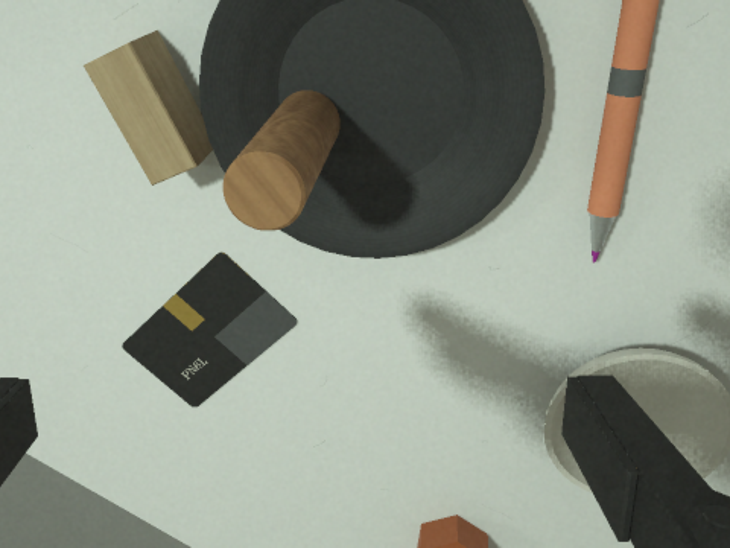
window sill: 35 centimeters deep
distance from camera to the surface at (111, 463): 43 centimeters
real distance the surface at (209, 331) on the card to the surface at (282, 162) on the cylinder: 17 centimeters
